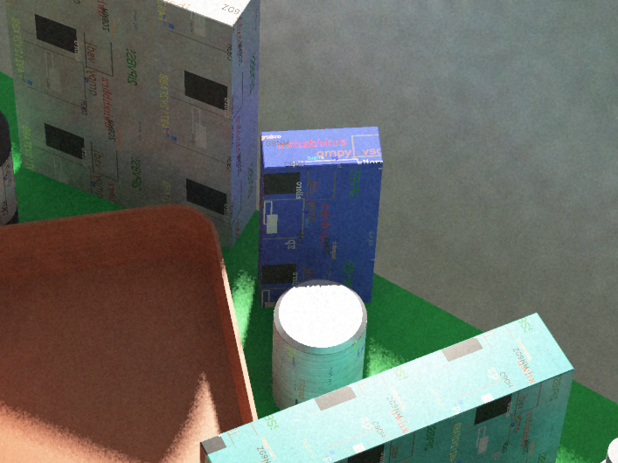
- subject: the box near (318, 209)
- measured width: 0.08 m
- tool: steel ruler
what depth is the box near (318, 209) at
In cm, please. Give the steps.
True span ~ 8.0 cm, as given
Endpoints: (259, 215), (377, 218)
Span in the image = sqrt((377 - 259)**2 + (218 - 215)**2) = 118 px
Focal length ~ 2470 px
Distance = focal length * true span / span in the image = 2470 * 8.0 / 118 = 167.5 cm
